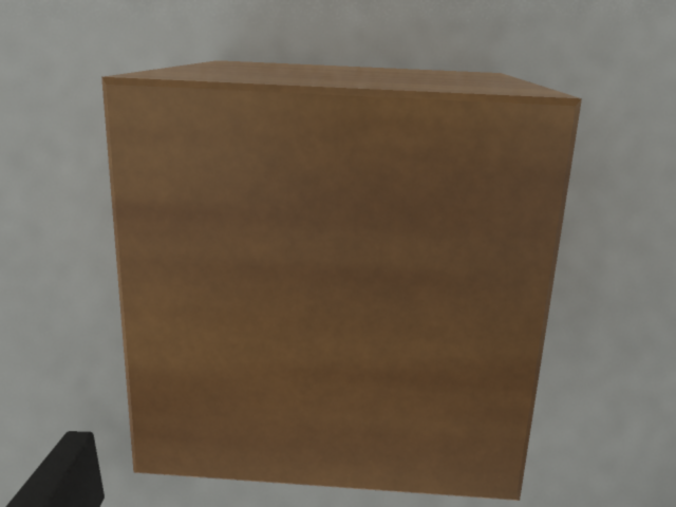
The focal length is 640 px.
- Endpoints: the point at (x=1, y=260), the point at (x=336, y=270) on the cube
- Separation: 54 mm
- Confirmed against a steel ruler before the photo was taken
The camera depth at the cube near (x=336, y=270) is 44 mm.
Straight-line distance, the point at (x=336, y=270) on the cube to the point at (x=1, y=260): 54 mm.
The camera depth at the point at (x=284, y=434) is 48 mm.
